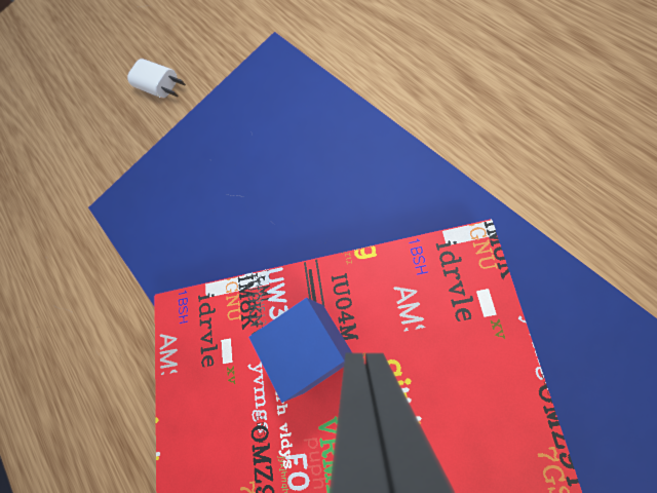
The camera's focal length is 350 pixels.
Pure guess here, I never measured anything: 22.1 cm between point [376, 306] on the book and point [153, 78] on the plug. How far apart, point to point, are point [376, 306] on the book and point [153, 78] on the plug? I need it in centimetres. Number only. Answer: 28.7
